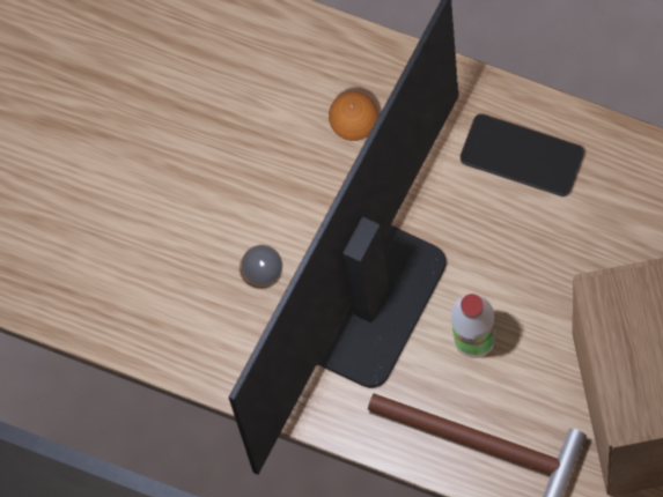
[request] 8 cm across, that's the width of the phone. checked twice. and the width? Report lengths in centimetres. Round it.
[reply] 8 cm
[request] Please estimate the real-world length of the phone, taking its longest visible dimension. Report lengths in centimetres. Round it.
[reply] 17 cm
